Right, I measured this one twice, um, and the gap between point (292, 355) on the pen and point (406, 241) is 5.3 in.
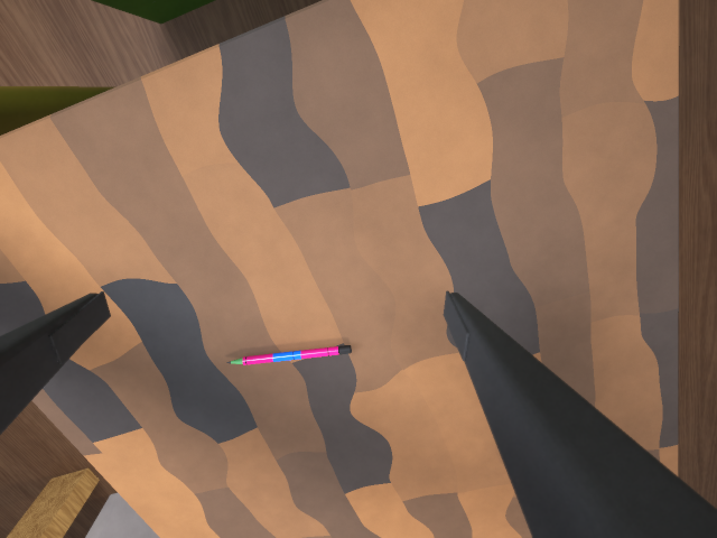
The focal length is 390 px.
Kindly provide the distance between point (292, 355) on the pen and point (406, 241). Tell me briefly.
According to the information above, 5.3 in.
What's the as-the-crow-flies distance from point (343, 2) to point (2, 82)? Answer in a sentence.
It comes to 45.5 in.
